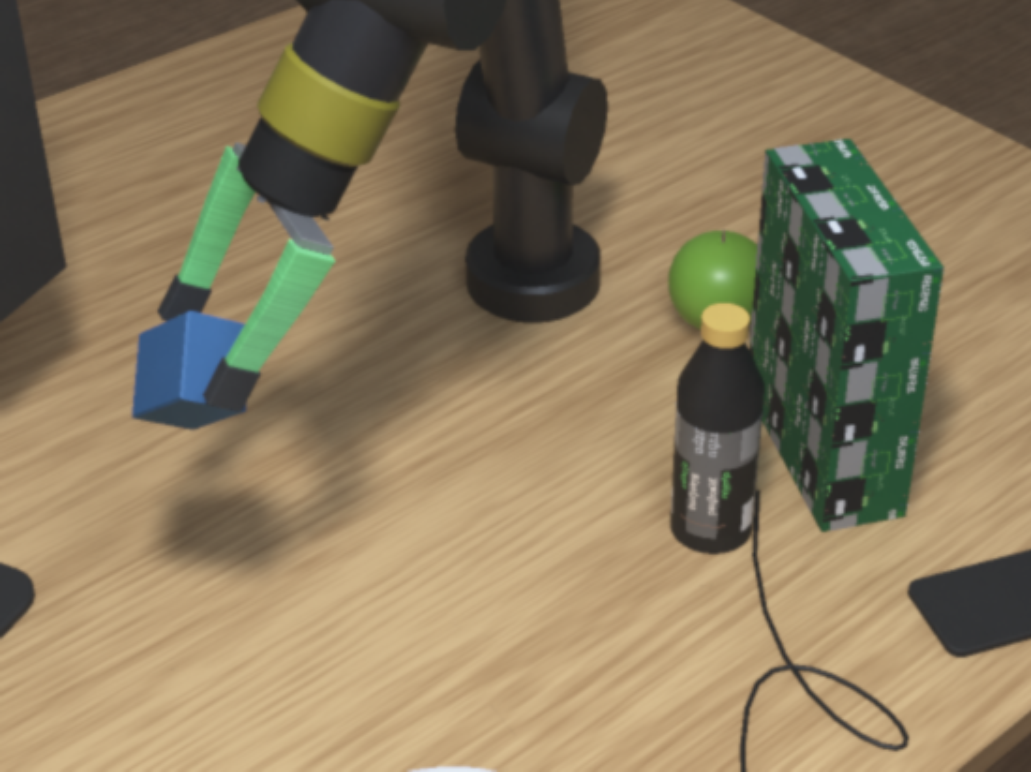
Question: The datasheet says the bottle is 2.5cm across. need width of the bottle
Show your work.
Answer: Physical size ≈ 2.5 cm (given)
No estimate is needed, so the answer is 2.5 cm.
